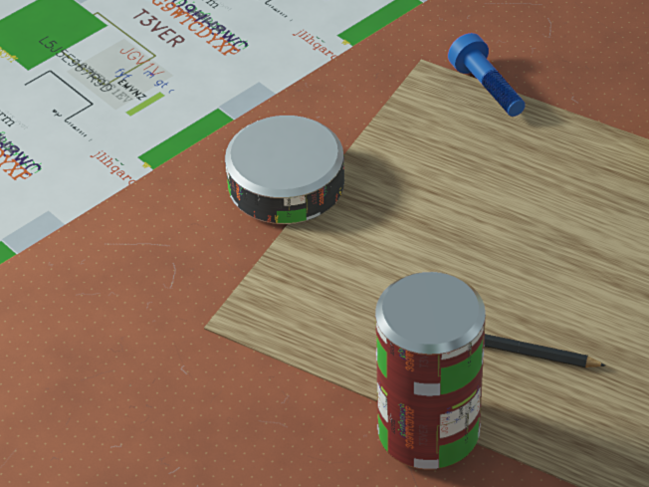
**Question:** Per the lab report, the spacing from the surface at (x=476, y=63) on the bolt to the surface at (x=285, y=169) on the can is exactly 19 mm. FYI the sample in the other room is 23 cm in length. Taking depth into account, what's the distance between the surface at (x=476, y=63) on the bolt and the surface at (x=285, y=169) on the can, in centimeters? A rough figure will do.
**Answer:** Roughly 19 cm. The 19 mm figure must have the wrong number or unit.

